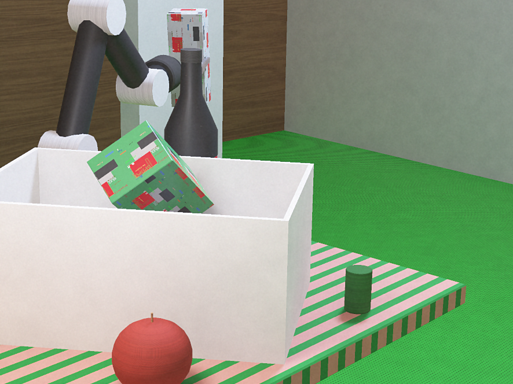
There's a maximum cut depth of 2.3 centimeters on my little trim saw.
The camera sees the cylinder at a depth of 128.3 centimeters.
